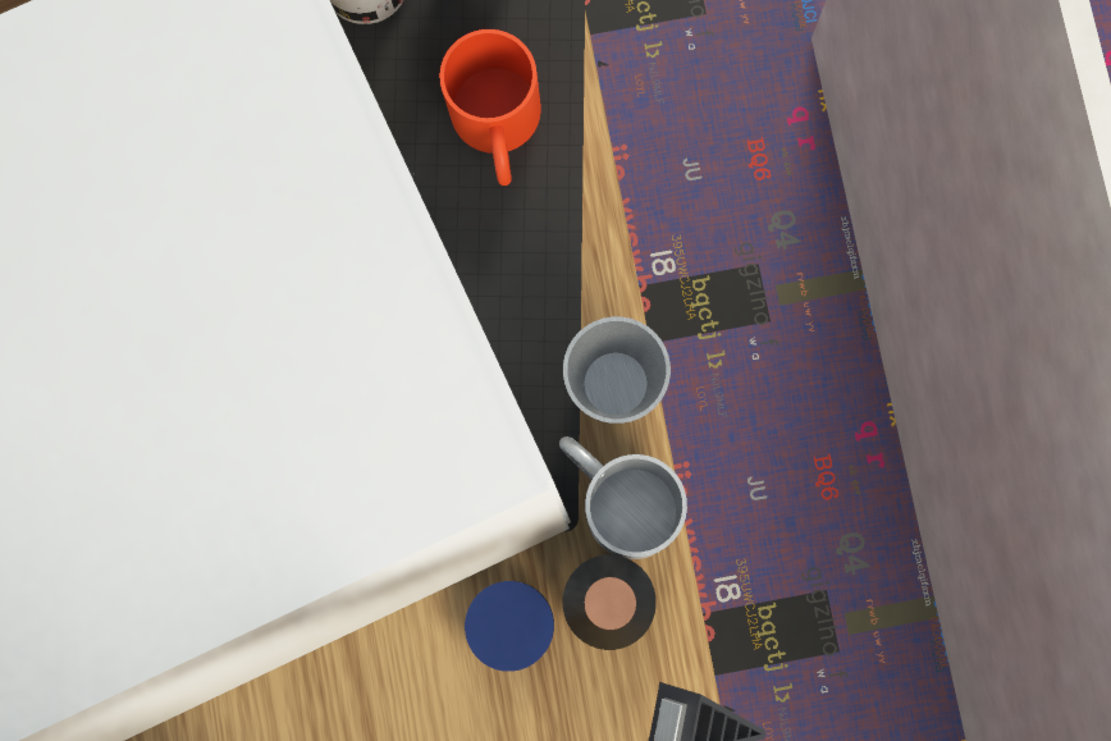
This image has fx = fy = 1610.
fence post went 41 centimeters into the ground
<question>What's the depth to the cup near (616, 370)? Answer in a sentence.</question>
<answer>In camera coordinates, the cup near (616, 370) has a depth of 119.3 centimeters.</answer>
